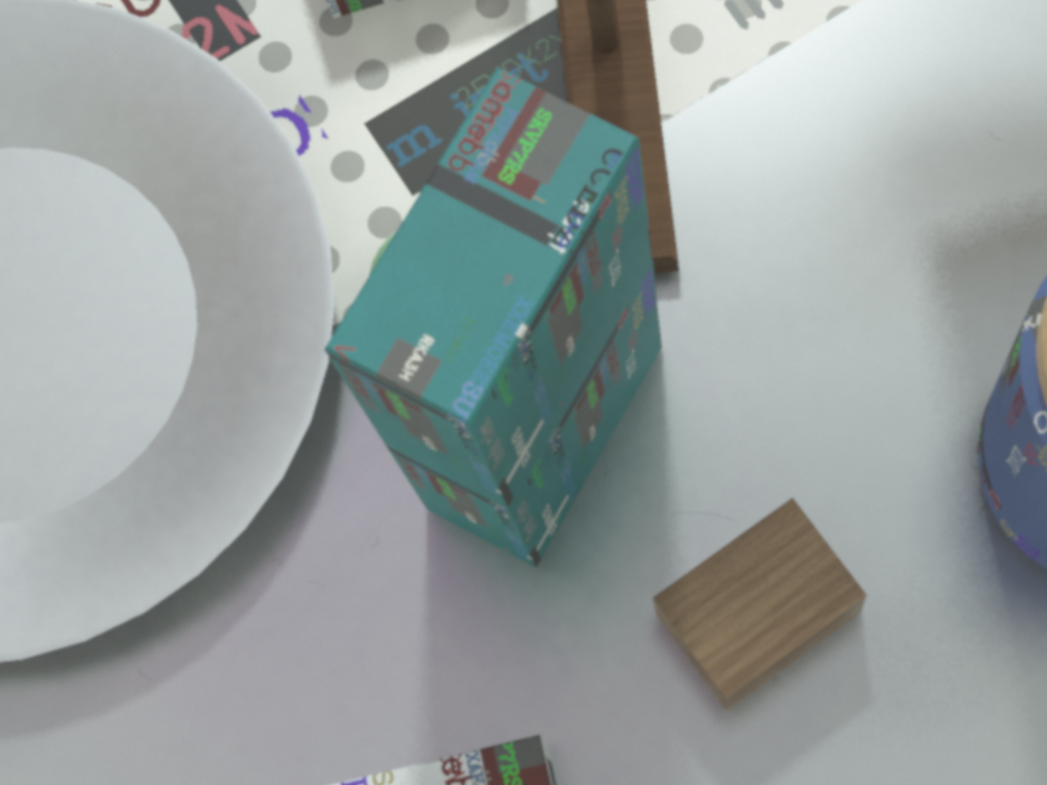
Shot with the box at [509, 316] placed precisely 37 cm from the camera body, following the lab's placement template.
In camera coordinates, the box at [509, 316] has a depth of 37 cm.
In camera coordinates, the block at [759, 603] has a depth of 46.5 cm.
